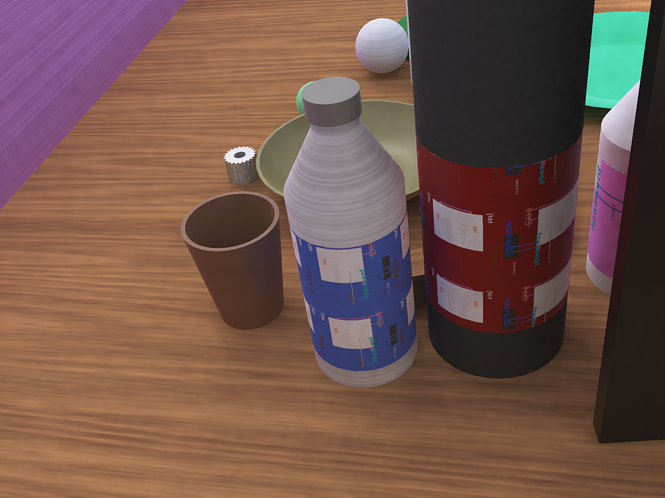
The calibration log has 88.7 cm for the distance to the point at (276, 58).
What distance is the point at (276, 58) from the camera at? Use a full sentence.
Seen from the camera, the point at (276, 58) lies at a depth of 88.7 cm.
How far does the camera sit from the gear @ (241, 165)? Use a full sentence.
Seen from the camera, the gear @ (241, 165) lies at a depth of 66.8 cm.
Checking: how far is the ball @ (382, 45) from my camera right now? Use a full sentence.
The camera sees the ball @ (382, 45) at a depth of 78.2 cm.
